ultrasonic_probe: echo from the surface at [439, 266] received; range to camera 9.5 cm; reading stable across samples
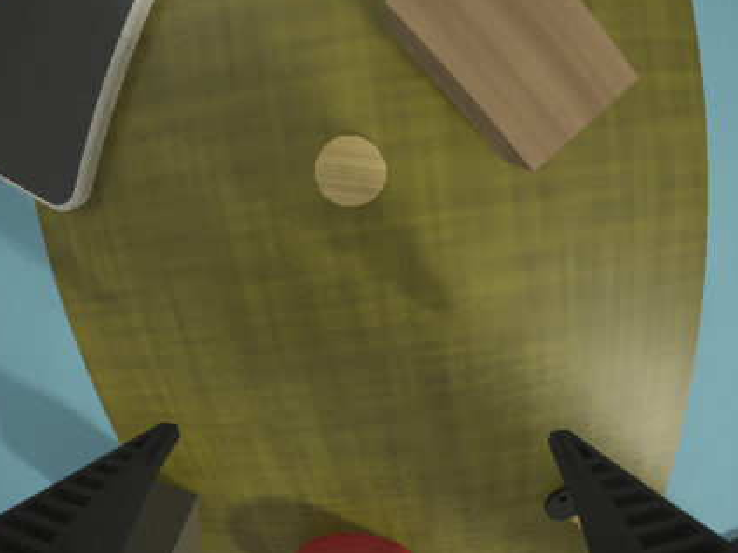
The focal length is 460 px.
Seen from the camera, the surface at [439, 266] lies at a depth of 9.5 cm.
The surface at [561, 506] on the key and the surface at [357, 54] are 13 cm apart.
